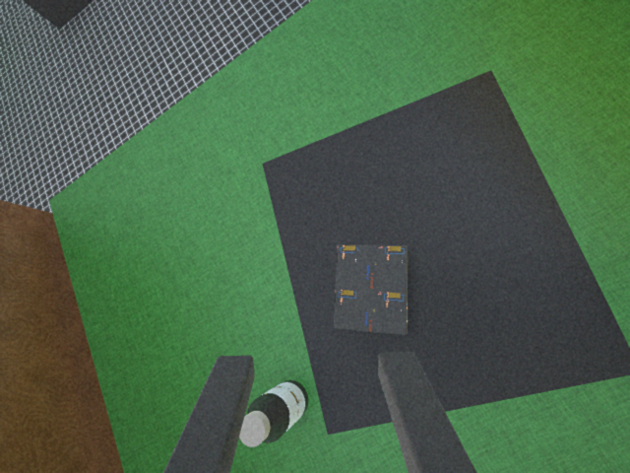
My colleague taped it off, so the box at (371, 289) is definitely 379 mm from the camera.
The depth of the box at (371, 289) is 379 mm.
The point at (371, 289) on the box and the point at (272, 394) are 161 mm apart.
